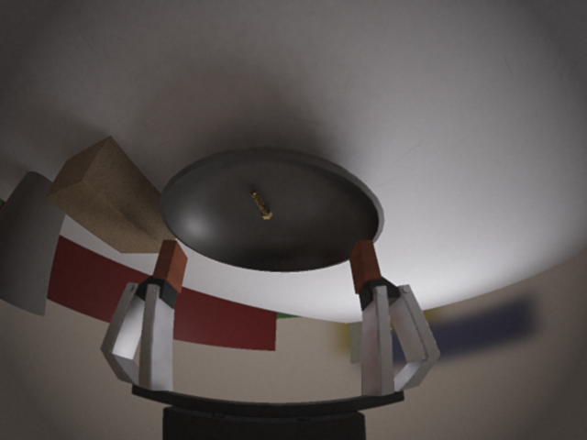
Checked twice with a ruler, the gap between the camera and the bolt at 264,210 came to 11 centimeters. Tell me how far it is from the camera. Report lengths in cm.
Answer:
11 cm
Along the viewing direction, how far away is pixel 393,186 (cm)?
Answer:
10.1 cm
